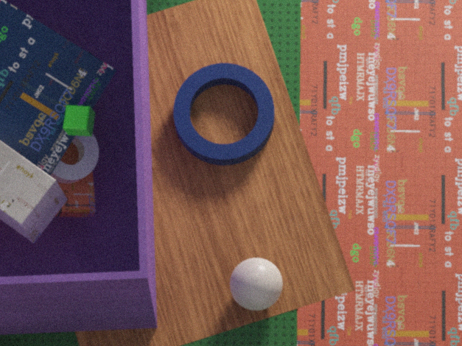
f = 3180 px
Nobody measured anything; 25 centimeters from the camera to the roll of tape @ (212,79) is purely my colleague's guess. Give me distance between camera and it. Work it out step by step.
Real size: about 11.1 cm
Opposite edges: (173, 114), (274, 114)
Size in pixels = 274 - 173 = 101 px
Depth = focal length * real size / size in pixels = 3180 * 11.1 / 101 = 349.5 cm
